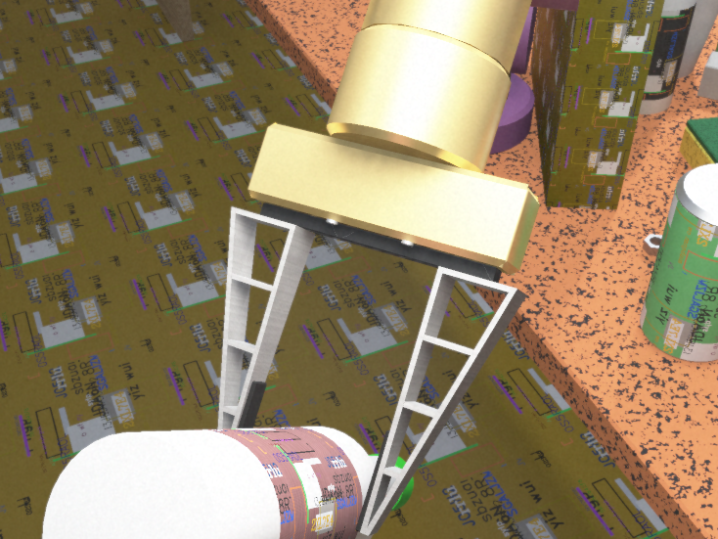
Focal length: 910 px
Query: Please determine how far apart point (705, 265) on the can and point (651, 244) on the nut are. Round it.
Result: 14 cm
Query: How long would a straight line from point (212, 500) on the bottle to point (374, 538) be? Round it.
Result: 129 cm
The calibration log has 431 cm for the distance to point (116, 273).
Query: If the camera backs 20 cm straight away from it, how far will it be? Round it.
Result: 451 cm
